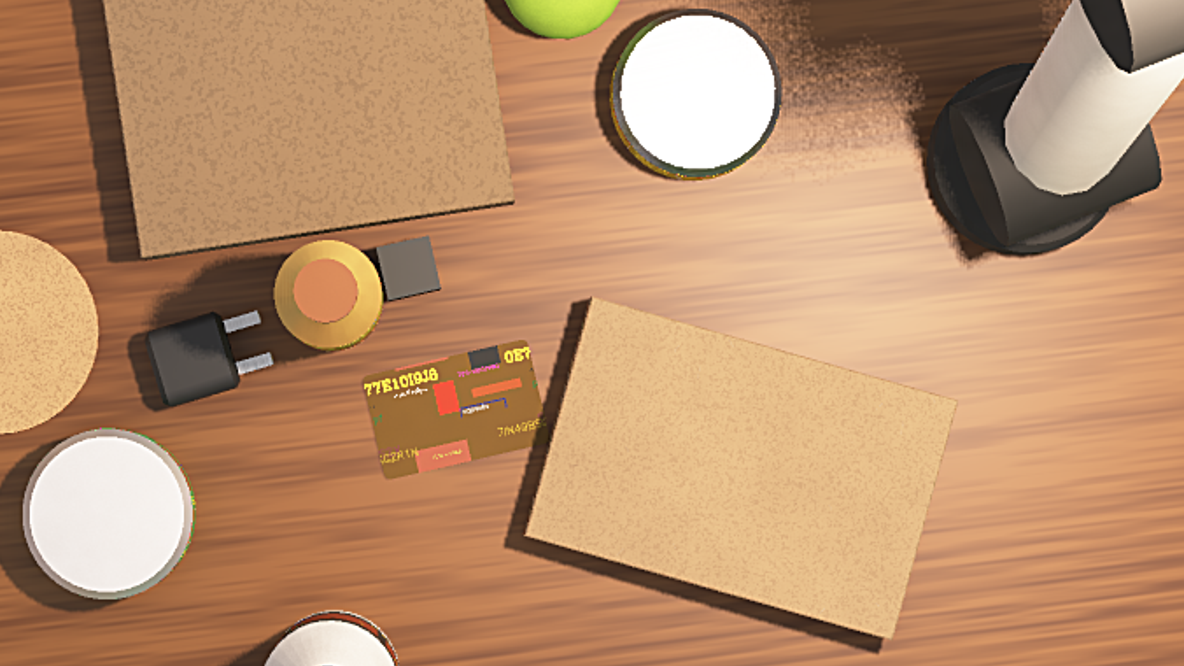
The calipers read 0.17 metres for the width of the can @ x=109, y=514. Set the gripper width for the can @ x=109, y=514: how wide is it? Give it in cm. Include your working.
True span = 17.0 cm (your figure)
So the width is 17.0 cm.
